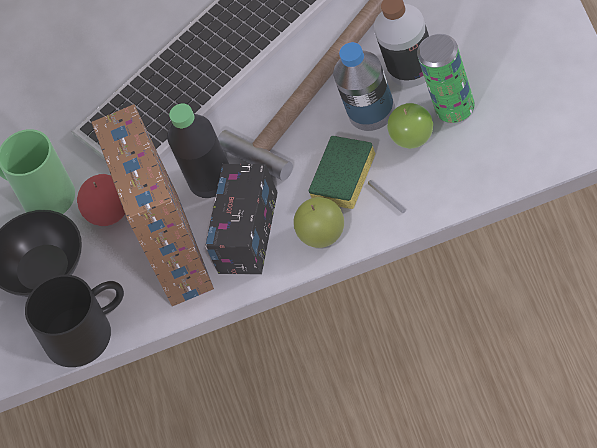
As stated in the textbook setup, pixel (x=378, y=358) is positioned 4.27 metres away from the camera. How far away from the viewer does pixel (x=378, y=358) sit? 4.27 metres.
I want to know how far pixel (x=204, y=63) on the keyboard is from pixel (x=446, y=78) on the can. Approximately 0.38 metres.
